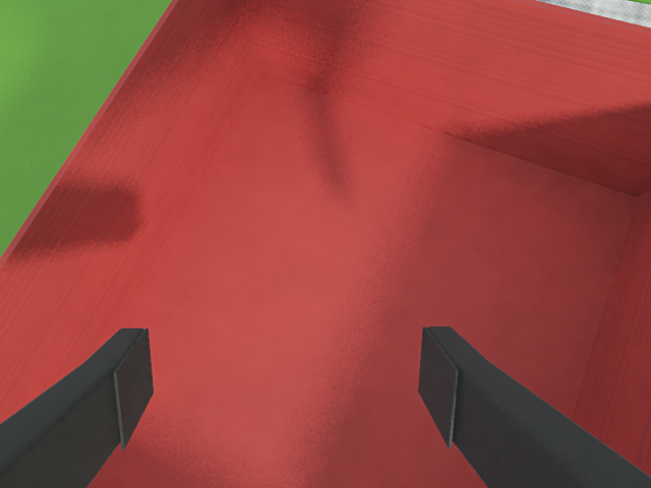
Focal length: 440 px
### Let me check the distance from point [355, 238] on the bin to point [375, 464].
Roughly 9.7 cm in a straight line.

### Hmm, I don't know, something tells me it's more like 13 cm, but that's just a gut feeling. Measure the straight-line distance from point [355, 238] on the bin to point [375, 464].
I'd say 9.7 cm.

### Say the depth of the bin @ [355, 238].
It's 21 cm away.

